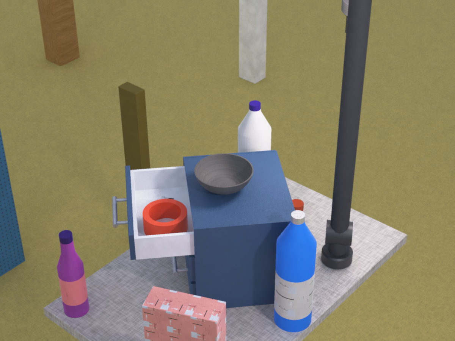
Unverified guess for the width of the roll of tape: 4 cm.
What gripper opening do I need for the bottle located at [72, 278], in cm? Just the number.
6
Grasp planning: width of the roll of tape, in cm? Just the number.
10
